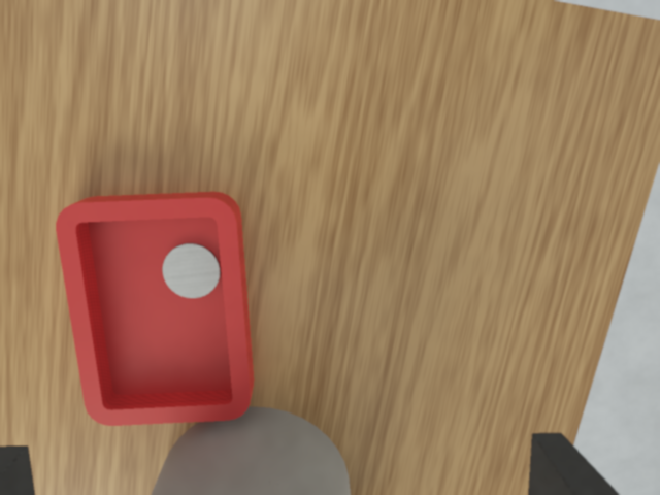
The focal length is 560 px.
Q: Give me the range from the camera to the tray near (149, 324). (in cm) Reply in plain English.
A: The depth of the tray near (149, 324) is 23.9 cm.
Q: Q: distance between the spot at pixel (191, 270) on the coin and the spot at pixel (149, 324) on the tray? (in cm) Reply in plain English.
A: The Euclidean distance from the spot at pixel (191, 270) on the coin to the spot at pixel (149, 324) on the tray measures 3.1 cm.
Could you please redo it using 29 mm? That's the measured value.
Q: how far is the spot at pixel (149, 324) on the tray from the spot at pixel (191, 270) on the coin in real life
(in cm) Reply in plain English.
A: Measured point to point, the spot at pixel (191, 270) on the coin and the spot at pixel (149, 324) on the tray are 2.9 cm apart.
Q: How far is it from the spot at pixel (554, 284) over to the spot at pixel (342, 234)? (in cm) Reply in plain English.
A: The distance from the spot at pixel (554, 284) to the spot at pixel (342, 234) is 8.8 cm.
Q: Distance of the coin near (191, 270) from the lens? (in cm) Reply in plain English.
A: The coin near (191, 270) has a depth from the camera of 21.4 cm.
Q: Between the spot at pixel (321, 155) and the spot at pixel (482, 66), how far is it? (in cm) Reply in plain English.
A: The Euclidean distance from the spot at pixel (482, 66) to the spot at pixel (321, 155) measures 6.6 cm.
